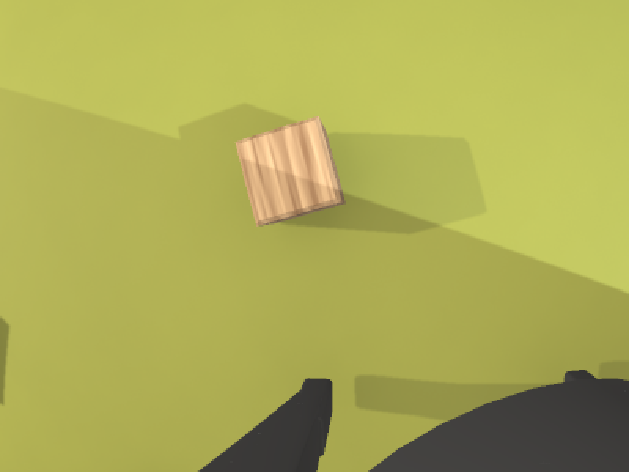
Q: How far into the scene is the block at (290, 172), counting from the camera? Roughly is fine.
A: Around 11 cm
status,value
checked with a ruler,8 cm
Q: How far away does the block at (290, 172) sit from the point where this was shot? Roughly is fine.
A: 8 cm
